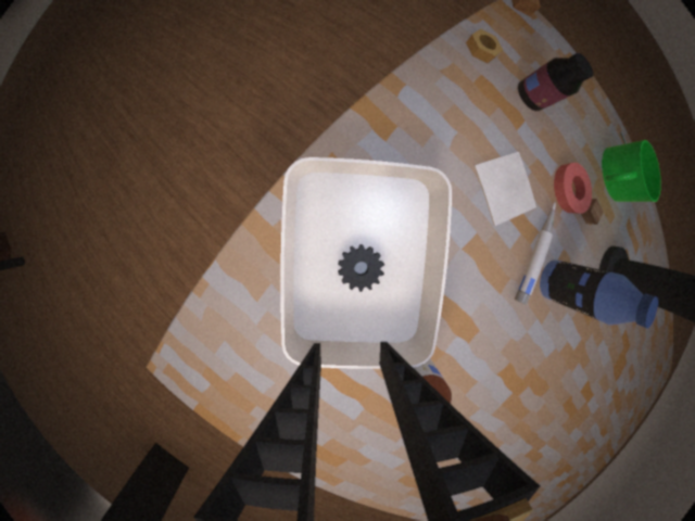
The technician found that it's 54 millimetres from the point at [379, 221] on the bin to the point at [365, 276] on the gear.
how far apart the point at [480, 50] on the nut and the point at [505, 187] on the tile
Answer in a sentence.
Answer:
I get 170 millimetres.
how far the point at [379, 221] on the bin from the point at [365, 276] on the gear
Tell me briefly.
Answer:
54 millimetres
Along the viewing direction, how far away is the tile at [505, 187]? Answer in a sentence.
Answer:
The camera is 249 millimetres from the tile at [505, 187].
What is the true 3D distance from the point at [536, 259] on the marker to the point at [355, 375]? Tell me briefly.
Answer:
Straight line: 248 millimetres.
